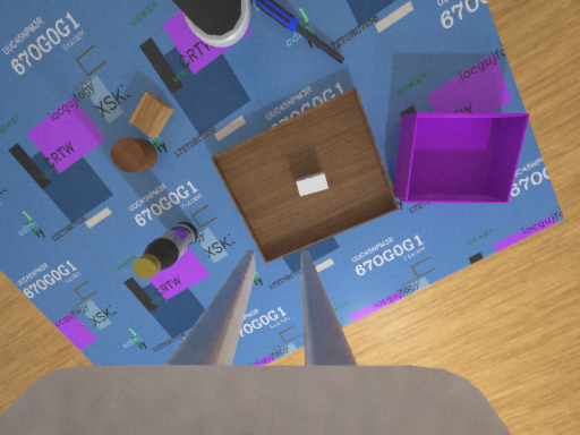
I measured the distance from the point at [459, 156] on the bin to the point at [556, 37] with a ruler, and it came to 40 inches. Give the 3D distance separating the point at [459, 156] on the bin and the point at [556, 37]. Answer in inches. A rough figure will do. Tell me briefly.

From what you told me, 40 inches.

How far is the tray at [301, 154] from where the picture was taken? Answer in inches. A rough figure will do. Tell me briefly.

That's 17 inches.

